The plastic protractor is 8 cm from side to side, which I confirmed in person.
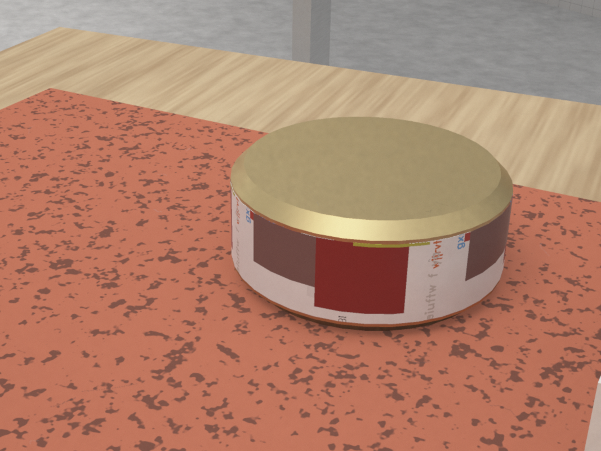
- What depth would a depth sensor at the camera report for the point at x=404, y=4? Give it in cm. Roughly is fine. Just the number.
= 360
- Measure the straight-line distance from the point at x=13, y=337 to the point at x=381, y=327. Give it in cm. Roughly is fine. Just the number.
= 10
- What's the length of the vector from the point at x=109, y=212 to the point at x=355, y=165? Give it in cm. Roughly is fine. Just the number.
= 10
